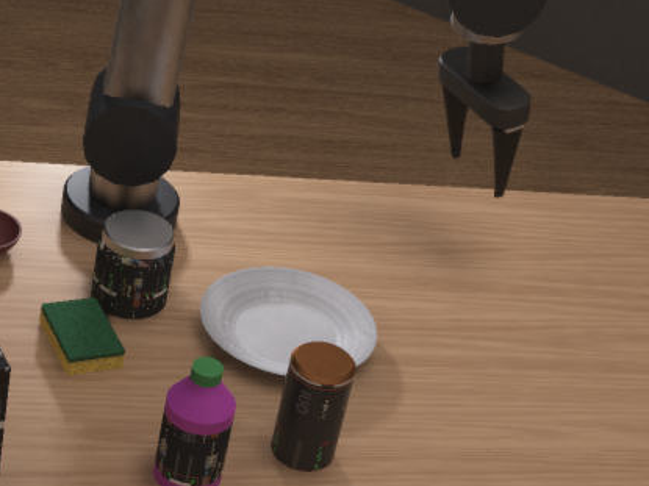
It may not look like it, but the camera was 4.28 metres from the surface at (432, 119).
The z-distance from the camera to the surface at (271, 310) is 1.91 metres.
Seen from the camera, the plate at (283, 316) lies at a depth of 1.91 metres.
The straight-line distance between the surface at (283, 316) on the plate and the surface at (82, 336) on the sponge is 0.25 metres.
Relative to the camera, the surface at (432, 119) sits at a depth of 4.28 metres.
